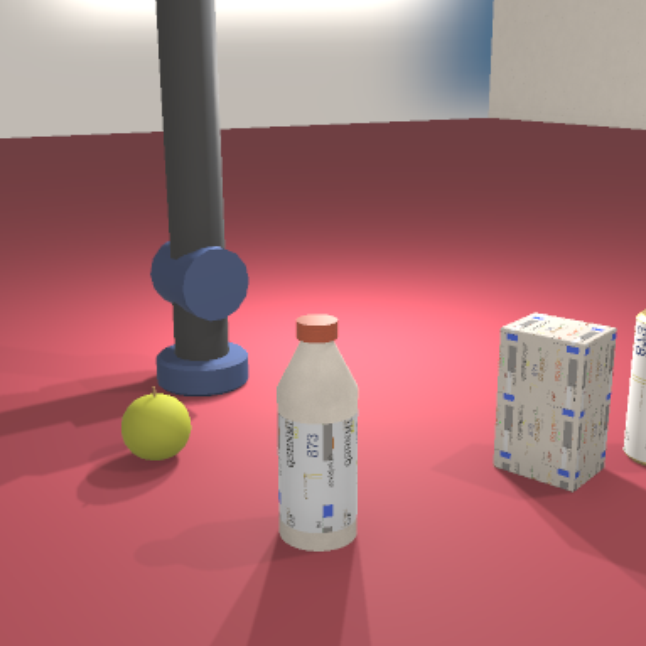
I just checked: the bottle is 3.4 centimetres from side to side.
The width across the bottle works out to 3.4 centimetres.
